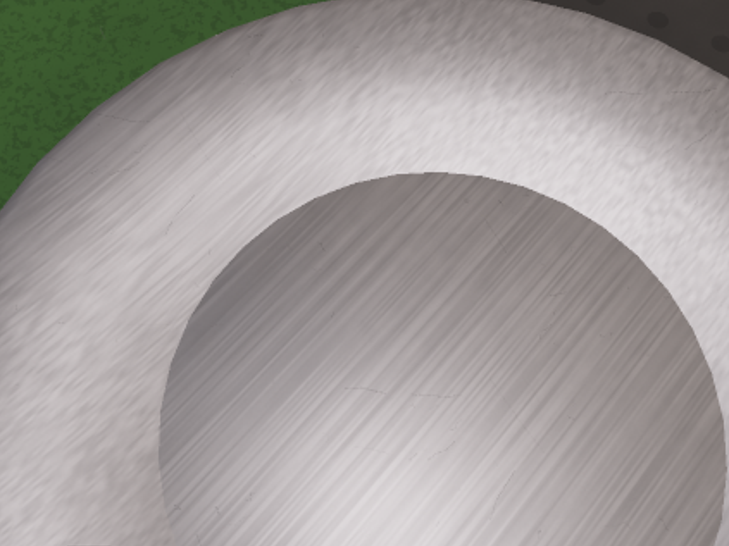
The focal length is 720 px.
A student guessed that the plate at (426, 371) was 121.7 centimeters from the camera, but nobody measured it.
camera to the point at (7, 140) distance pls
22.5 centimeters
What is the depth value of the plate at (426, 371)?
19 centimeters
